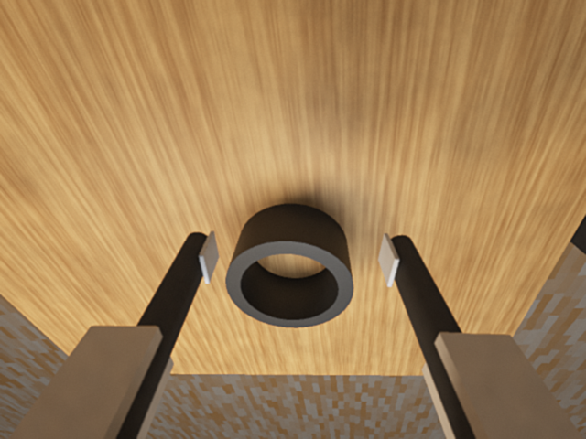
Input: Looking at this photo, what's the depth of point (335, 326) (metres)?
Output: 0.317m
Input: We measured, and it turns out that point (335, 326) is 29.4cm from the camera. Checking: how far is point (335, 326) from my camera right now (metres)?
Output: 0.294m
